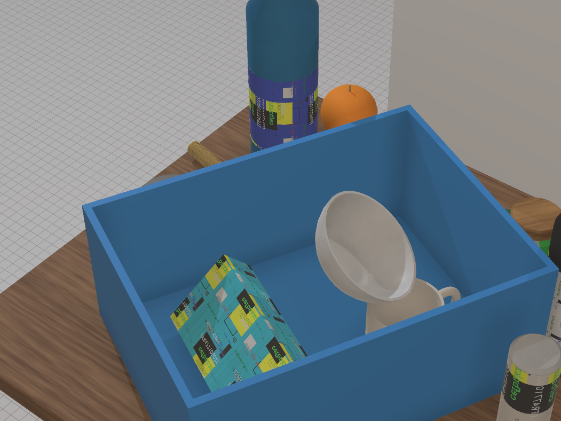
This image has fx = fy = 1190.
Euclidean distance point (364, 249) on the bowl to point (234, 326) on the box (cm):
17.1
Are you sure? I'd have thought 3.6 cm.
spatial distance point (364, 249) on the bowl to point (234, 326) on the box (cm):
17.1
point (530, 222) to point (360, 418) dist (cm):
27.8
